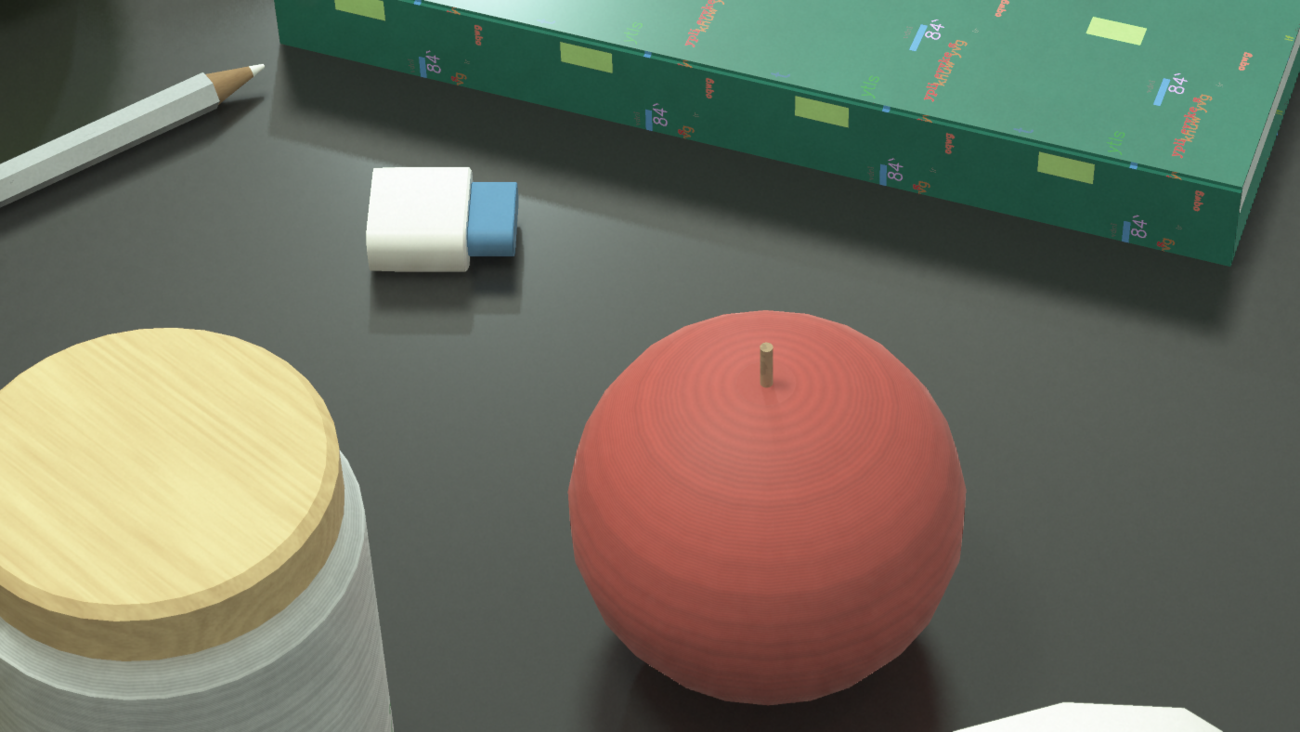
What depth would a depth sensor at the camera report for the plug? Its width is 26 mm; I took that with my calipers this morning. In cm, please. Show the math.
Physical size = 2.6 cm, as given
Edges: (368, 219), (516, 219)
Apparent size = 516 - 368 = 148 px
Focal length ≈ 3460 px
Depth = focal length · physical size / apparent size = 3460 · 2.6 / 148 = 60.8 cm
